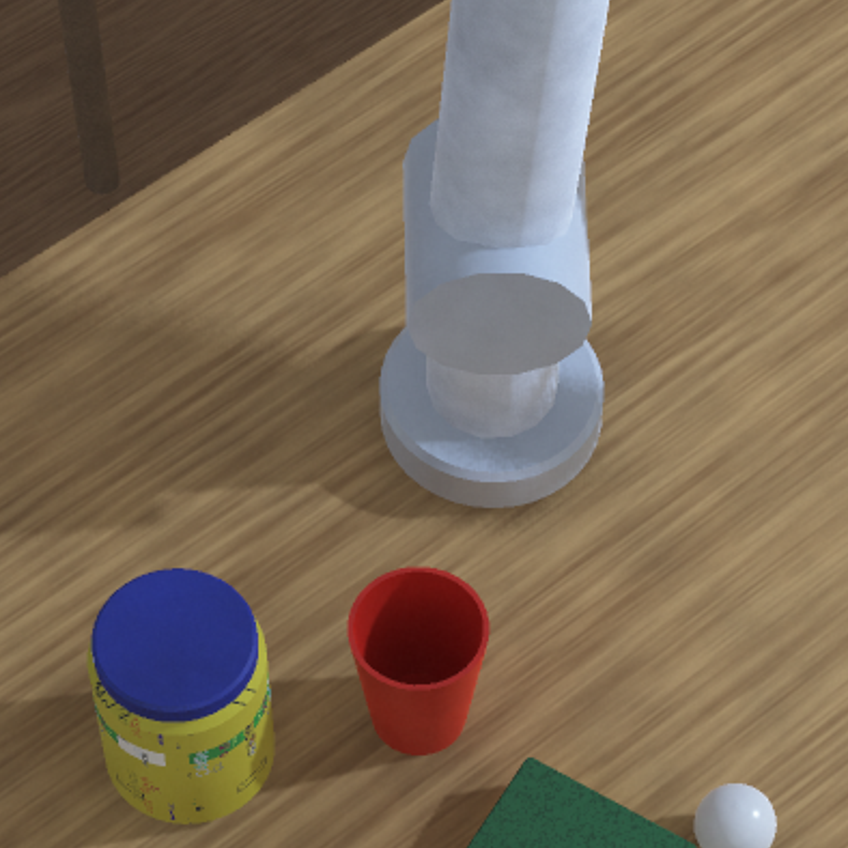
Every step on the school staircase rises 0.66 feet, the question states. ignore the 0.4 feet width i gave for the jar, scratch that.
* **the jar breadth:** 0.3 feet
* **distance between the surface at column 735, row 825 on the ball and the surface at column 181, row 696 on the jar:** 0.9 feet
